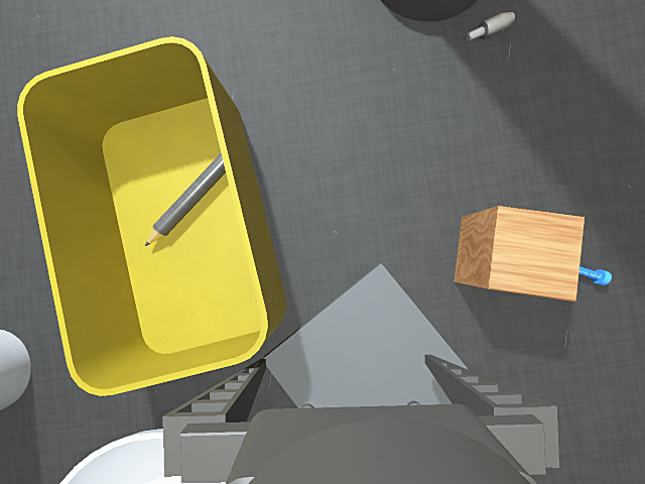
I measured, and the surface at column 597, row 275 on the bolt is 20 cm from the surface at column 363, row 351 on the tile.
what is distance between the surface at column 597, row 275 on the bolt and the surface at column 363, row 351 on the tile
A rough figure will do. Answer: 20 cm
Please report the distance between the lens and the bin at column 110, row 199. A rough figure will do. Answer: about 25 cm
